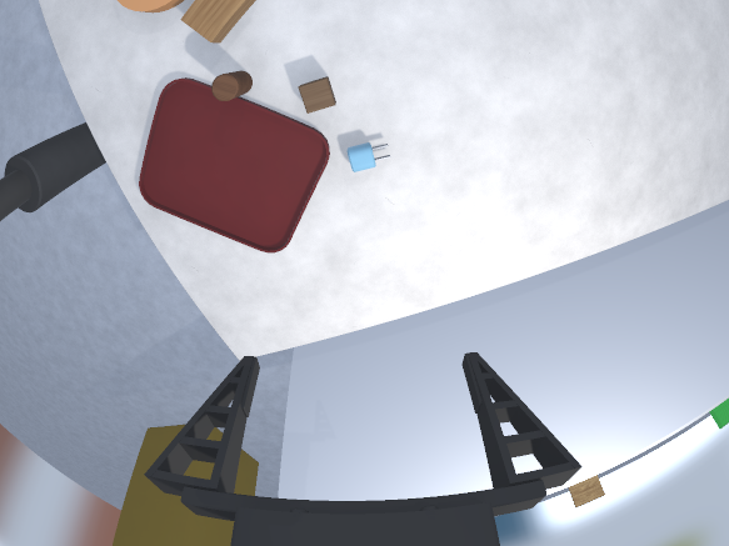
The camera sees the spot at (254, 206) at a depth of 399 mm.
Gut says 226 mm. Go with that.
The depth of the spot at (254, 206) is 399 mm.
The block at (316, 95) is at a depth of 309 mm.
